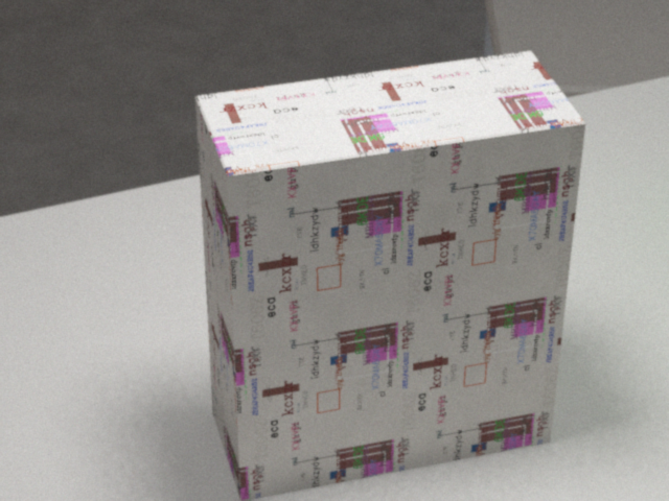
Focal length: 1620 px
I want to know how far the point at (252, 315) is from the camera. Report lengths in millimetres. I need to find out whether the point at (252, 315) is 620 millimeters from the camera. 702 millimeters.
